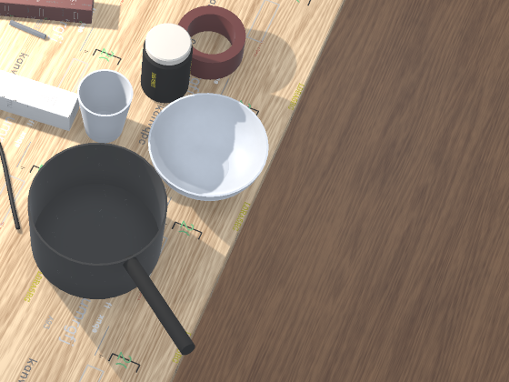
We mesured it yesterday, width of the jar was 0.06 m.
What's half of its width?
It works out to 0.03 m.
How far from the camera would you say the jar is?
The camera is 2.16 m from the jar.
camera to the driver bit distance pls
It's 2.28 m away.
